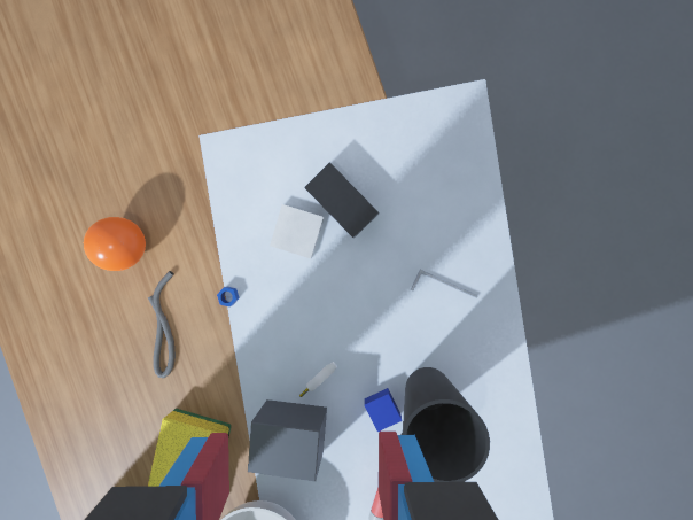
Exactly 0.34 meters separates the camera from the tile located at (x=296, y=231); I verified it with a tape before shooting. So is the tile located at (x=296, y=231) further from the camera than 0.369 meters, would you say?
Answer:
Nope.
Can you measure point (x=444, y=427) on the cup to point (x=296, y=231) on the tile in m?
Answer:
Straight line: 0.194 meters.
